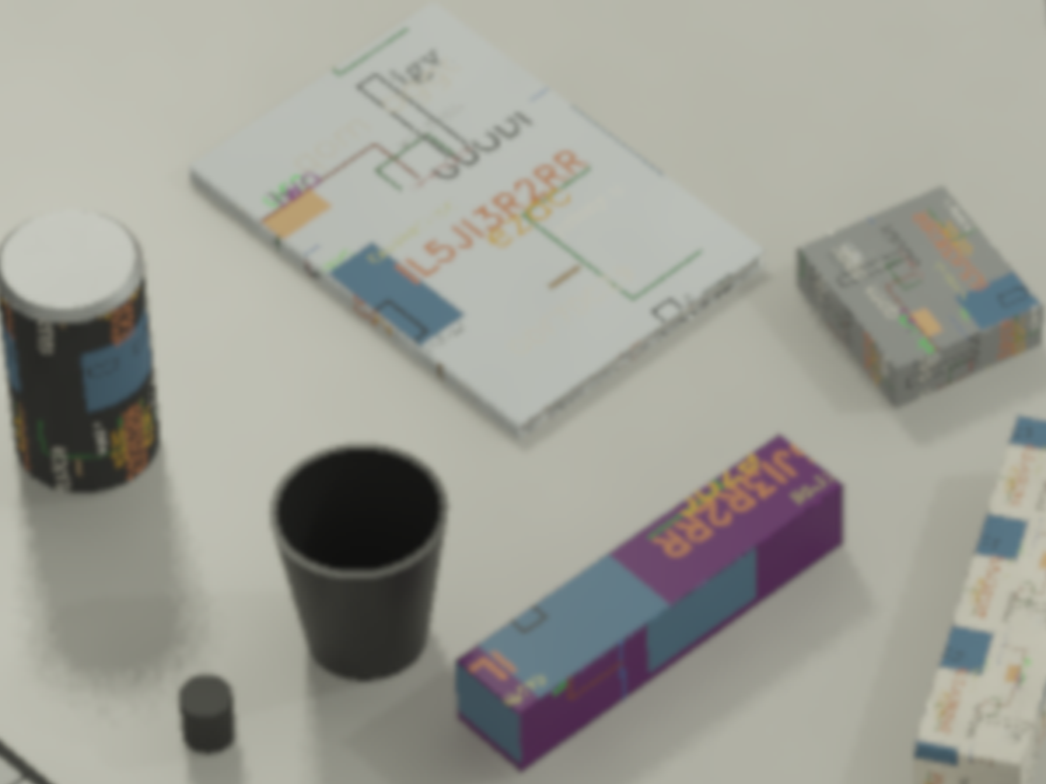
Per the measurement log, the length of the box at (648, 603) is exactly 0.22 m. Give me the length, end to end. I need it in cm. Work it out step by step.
Physical size: about 22.0 cm (as stated)
There's nothing to calculate: the length is 22.0 cm.
